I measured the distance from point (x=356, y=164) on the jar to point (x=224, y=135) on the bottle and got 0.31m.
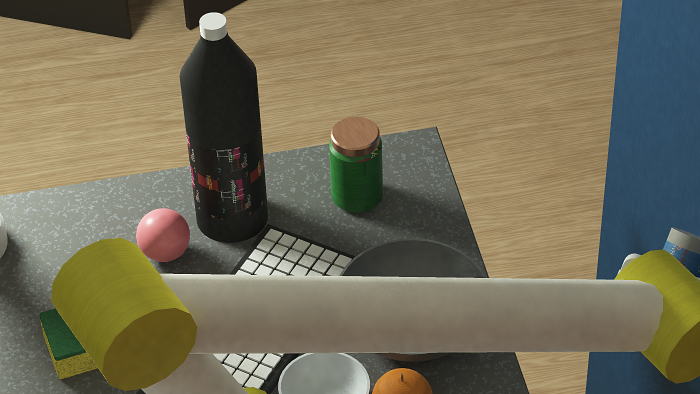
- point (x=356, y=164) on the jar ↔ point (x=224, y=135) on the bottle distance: 0.31m
